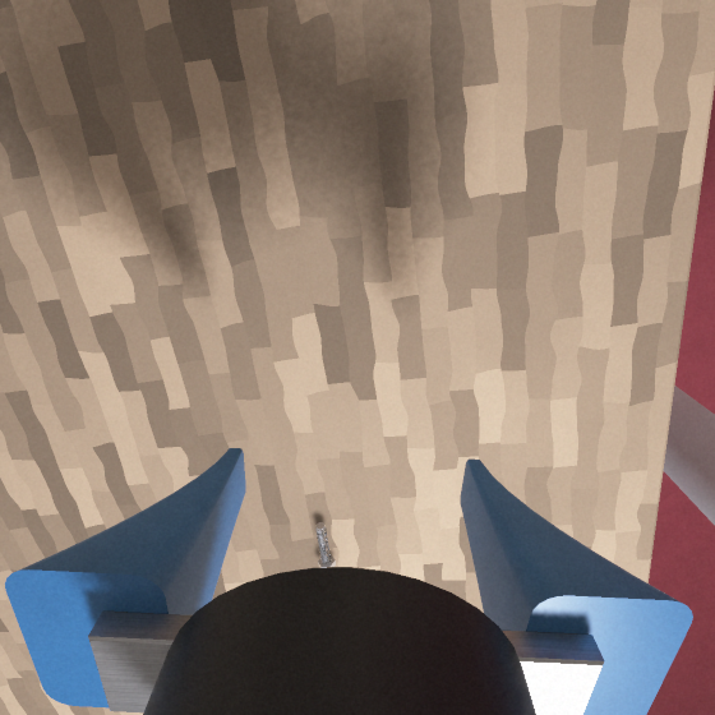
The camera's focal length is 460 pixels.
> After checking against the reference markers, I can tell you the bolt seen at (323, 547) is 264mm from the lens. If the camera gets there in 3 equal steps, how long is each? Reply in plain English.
That would be 88mm.
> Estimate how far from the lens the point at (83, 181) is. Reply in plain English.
The distance between the lens and the point at (83, 181) is 202mm.
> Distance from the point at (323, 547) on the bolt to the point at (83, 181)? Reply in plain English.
Straight-line distance, the point at (323, 547) on the bolt to the point at (83, 181): 218mm.
